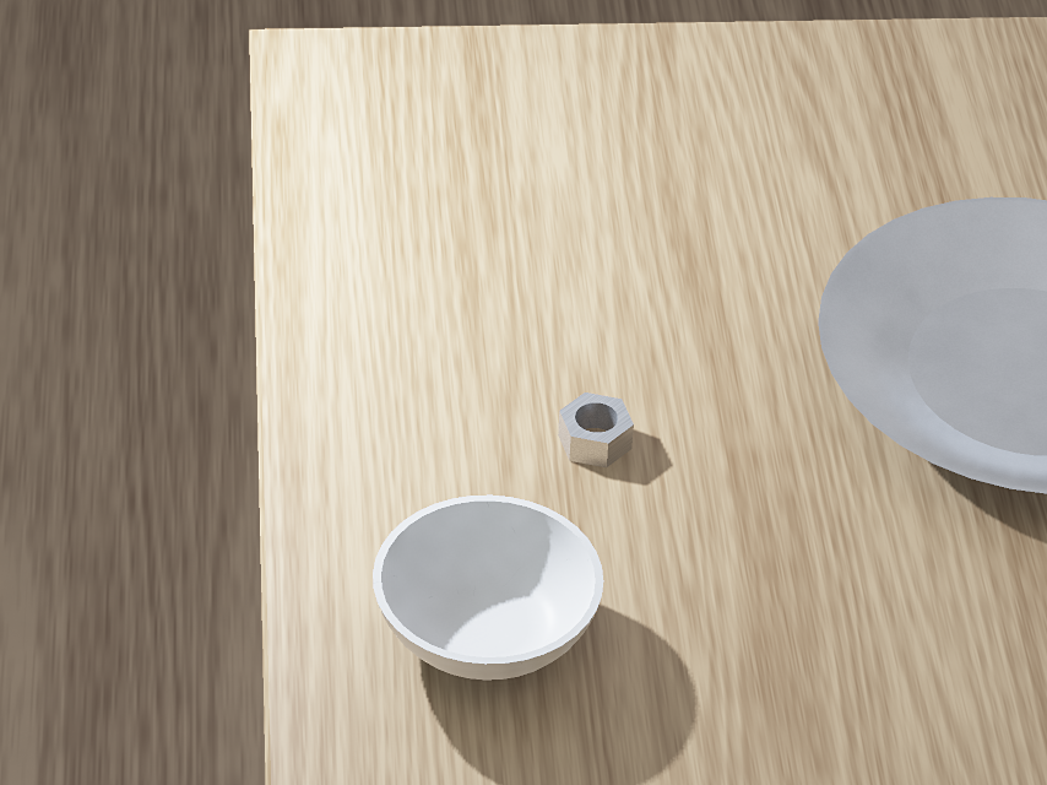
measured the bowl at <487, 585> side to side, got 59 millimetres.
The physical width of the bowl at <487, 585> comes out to 59 millimetres.
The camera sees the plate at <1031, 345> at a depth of 822 millimetres.
